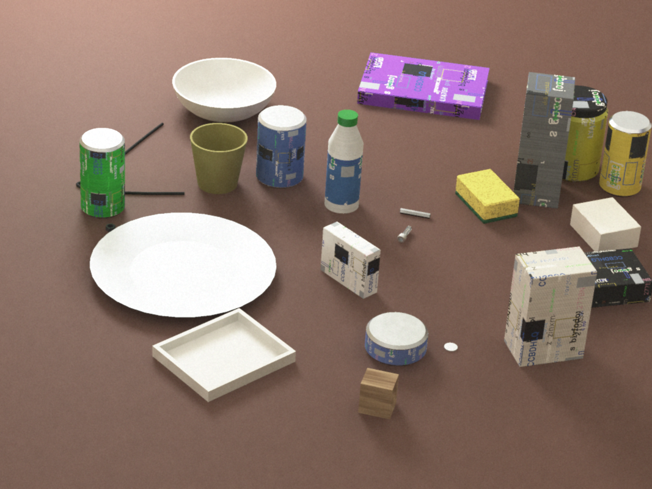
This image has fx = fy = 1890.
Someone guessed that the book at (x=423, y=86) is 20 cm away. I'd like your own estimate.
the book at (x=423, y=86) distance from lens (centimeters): 317
